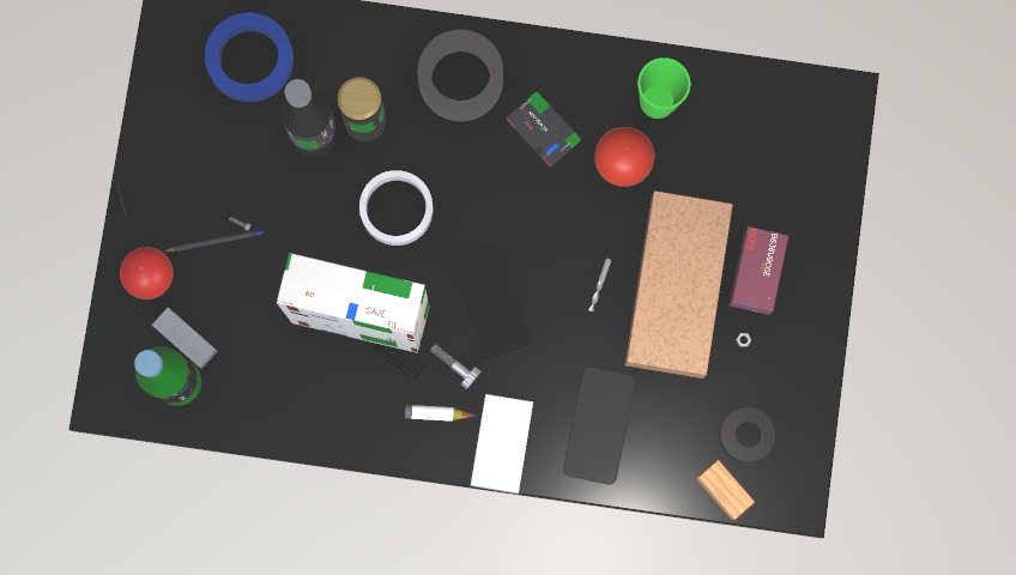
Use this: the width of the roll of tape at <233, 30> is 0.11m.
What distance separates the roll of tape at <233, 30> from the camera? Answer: Approx. 2.56m
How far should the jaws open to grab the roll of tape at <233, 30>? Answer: 0.11m
